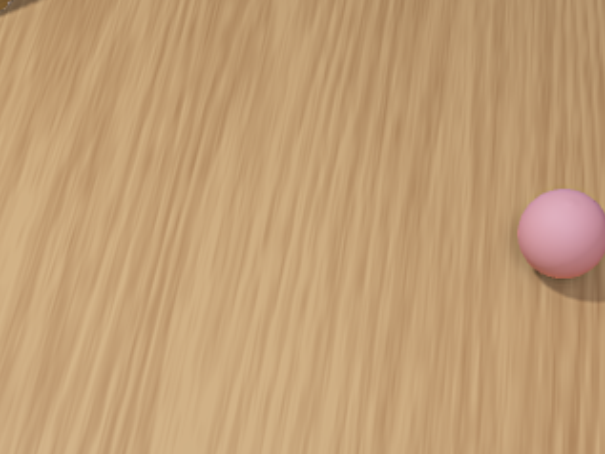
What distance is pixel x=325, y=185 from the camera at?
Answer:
1023 millimetres
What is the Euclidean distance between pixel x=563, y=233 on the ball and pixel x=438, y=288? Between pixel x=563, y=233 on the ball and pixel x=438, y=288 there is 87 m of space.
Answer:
About 87 millimetres, going by the photo. Is 87 m a typo?
